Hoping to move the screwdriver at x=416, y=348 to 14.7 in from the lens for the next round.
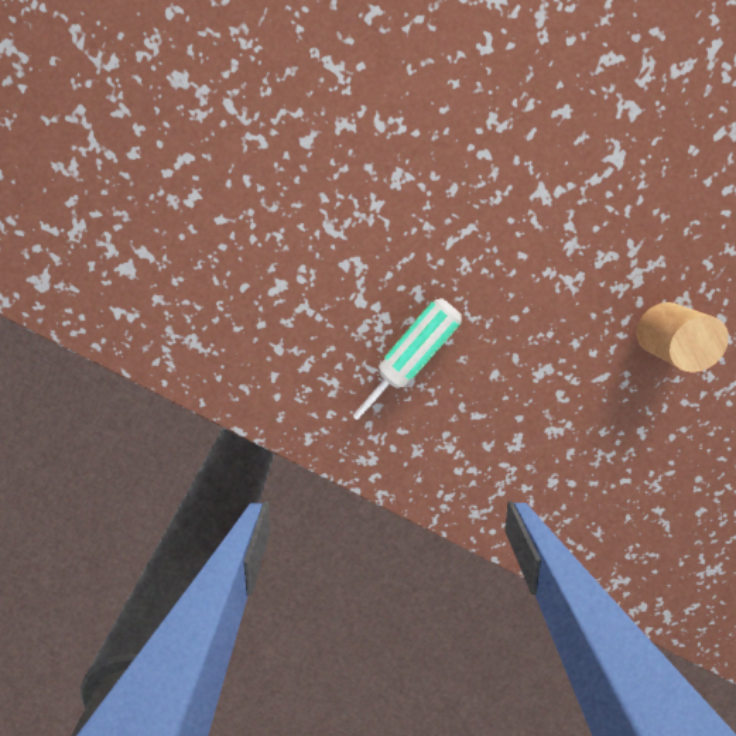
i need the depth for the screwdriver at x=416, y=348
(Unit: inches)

12.2 in.

